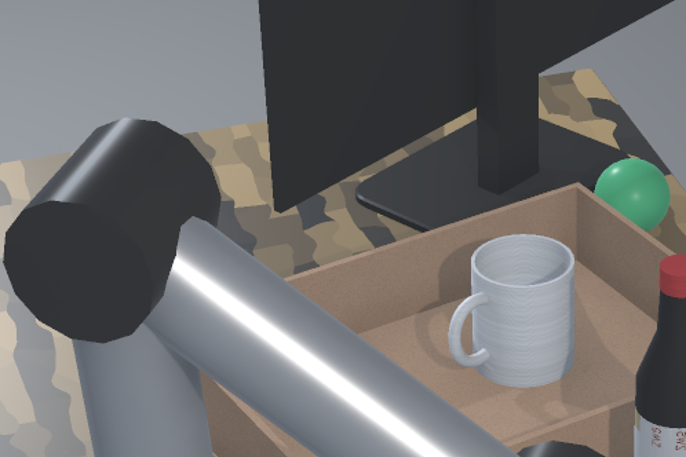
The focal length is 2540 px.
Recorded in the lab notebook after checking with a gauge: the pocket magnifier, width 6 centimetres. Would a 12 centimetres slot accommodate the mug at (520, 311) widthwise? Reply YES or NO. YES
